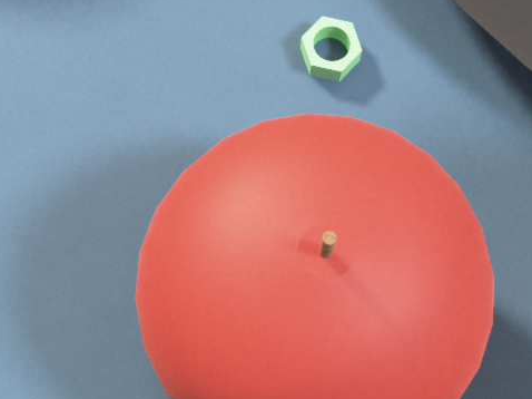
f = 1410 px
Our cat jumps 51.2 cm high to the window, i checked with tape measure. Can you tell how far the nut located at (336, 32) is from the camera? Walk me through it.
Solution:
Physical size ≈ 1.4 cm
Endpoints: (300, 42), (359, 55)
Apparent size = √((359 − 300)² + (55 − 42)²) = 60 px
Depth = focal length × physical size ÷ apparent size = 1410 × 1.4 ÷ 60 = 32.9 cm
